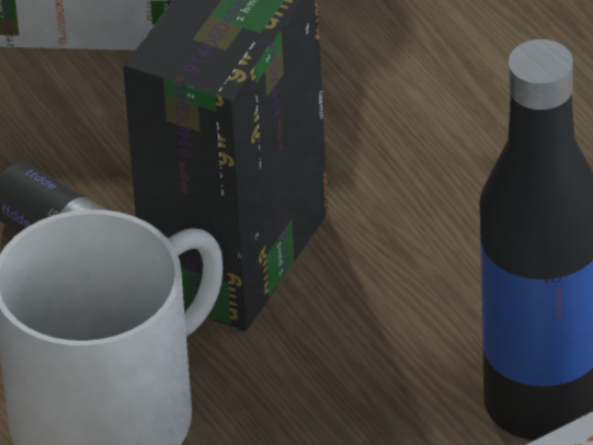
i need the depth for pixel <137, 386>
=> Roughly 2.64 metres.
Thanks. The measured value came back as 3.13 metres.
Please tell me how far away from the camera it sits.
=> 3.13 metres from the camera.
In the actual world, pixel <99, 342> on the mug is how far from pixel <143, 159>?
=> I get 0.15 metres.
